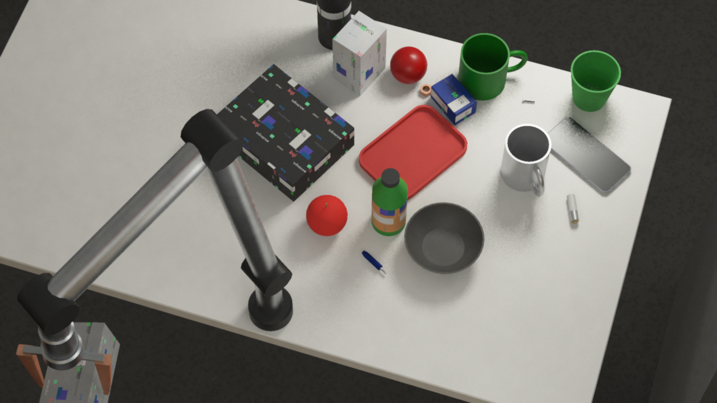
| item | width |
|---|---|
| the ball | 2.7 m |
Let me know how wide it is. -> Roughly 0.07 m. The 2.7 m figure must have the wrong number or unit.
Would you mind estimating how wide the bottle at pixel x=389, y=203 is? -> 0.06 m
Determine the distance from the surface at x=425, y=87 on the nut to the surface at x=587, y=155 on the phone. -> 0.31 m
